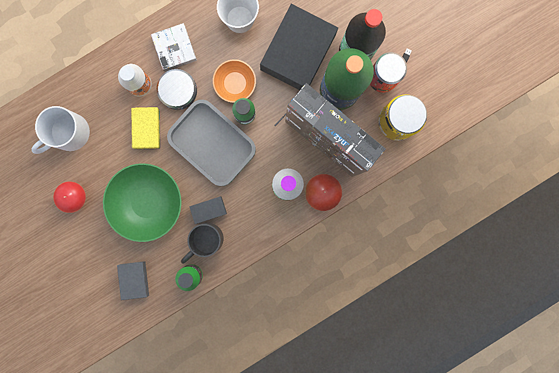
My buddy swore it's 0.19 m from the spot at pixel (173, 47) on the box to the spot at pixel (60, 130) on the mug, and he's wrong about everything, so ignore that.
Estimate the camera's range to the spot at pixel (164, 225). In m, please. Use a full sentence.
The range from the camera to the spot at pixel (164, 225) is 1.64 m.

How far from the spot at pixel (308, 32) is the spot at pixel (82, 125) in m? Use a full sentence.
Taking depth into account, the spot at pixel (82, 125) and the spot at pixel (308, 32) are 0.52 m apart.

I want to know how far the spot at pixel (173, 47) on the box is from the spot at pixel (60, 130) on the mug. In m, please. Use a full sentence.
A straight line from the spot at pixel (173, 47) on the box to the spot at pixel (60, 130) on the mug would be 0.31 m long.

